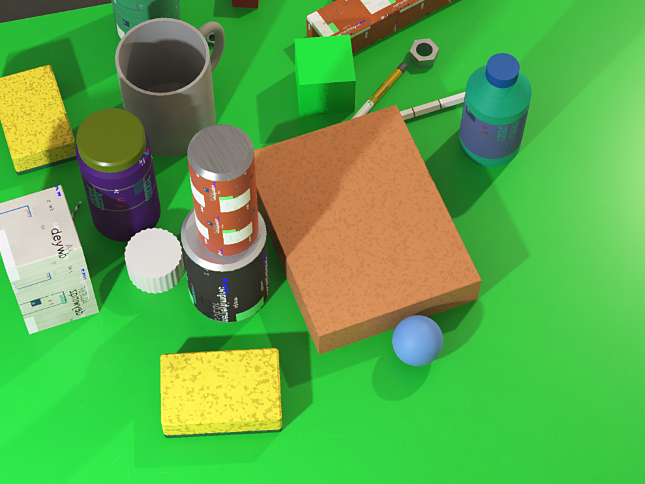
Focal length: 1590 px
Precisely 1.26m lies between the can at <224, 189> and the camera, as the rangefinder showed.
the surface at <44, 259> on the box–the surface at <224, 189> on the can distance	0.19m
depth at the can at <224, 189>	1.26m
